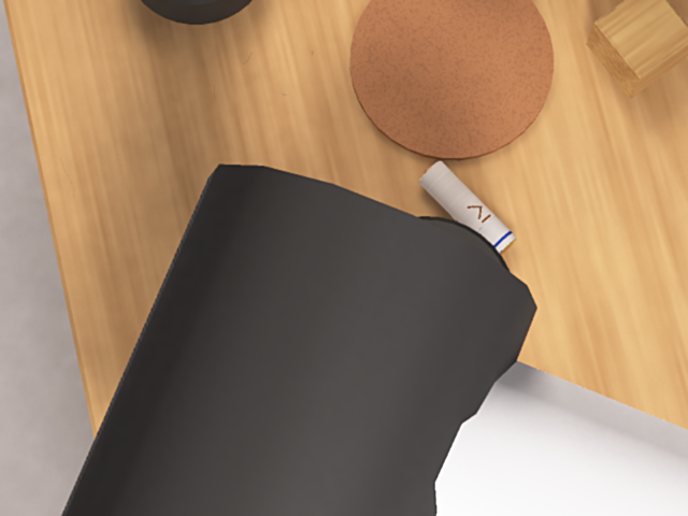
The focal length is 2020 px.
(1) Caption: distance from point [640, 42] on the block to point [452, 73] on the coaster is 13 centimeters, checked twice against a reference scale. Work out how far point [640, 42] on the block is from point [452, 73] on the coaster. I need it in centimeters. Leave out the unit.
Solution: 13
